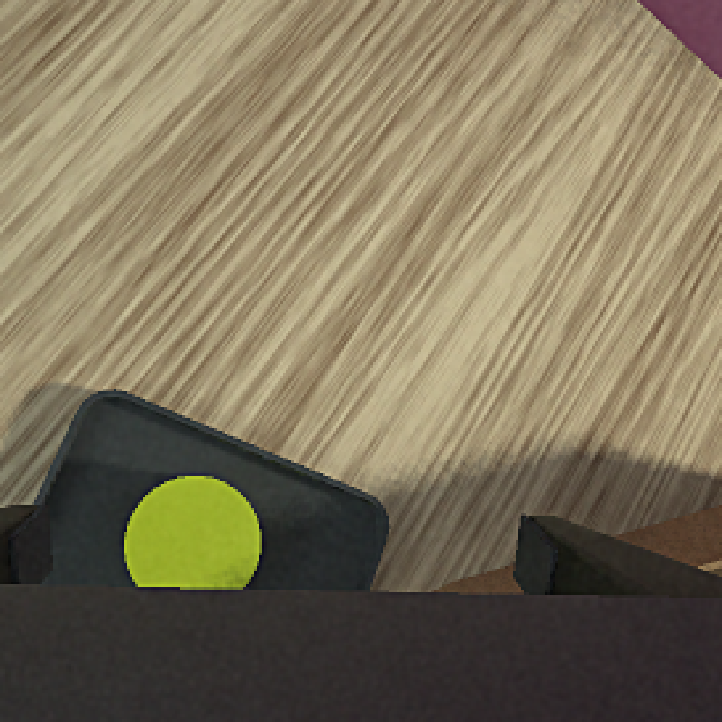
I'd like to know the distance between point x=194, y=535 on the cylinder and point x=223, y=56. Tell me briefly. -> Estimated: 192 millimetres.
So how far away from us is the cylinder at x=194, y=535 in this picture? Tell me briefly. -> Somewhere near 191 millimetres.
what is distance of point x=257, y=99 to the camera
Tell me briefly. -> Roughly 263 millimetres.
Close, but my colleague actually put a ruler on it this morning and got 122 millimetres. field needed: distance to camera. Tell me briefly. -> 122 millimetres, going by the figure you gave.
